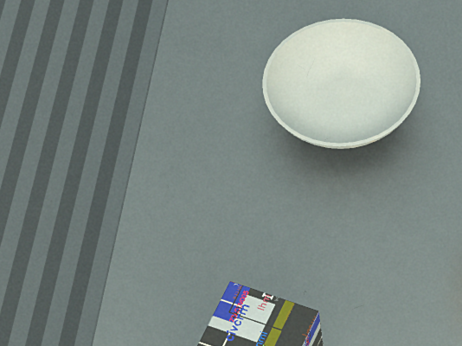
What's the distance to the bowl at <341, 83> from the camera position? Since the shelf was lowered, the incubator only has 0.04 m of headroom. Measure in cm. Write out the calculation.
True size ≈ 12.2 cm
Edges: (263, 83), (420, 83)
Size in the image = 420 − 263 = 157 px
Focal length ≈ 1590 px
Depth = focal length × true size / size in the image = 1590 × 12.2 / 157 = 123.6 cm
